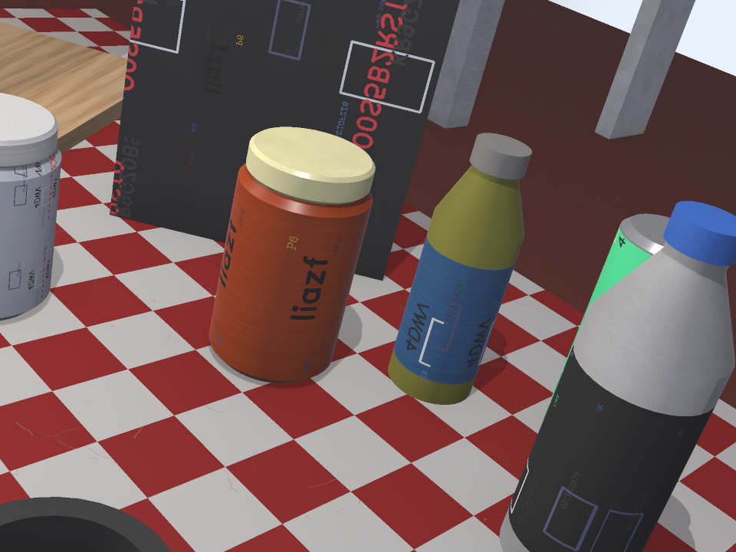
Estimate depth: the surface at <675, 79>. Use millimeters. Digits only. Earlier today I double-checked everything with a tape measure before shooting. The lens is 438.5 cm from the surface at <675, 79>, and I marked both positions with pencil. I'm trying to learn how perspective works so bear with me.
4385
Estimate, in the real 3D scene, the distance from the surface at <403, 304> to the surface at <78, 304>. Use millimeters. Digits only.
212
